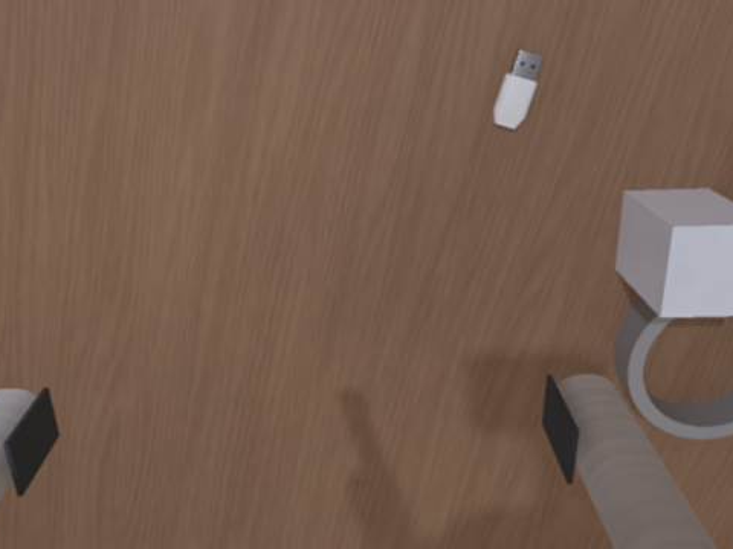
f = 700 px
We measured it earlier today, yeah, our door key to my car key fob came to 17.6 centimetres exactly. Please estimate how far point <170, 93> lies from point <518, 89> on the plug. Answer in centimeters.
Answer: 17.1 centimetres.
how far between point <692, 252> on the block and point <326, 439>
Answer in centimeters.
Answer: 22.7 centimetres.
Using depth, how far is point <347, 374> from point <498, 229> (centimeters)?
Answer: 11.9 centimetres.
